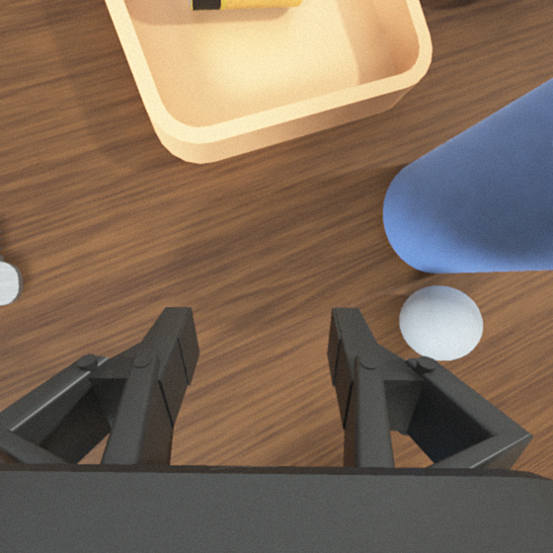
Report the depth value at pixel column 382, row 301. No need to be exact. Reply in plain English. Close to 20 centimetres.
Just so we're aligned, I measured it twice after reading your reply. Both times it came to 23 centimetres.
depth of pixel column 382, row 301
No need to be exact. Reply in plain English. The depth is 23 centimetres.
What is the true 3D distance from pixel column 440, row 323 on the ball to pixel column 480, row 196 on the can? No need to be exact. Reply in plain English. Straight line: 8 centimetres.
